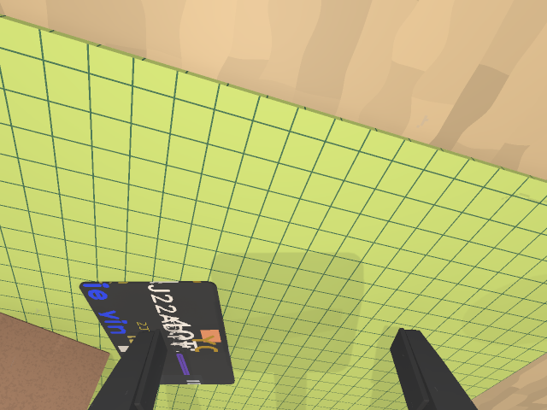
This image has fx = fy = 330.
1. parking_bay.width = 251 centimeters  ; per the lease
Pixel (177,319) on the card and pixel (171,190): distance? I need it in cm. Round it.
7 centimeters.
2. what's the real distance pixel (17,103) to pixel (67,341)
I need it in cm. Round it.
11 centimeters.
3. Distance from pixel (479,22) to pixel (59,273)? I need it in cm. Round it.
15 centimeters.
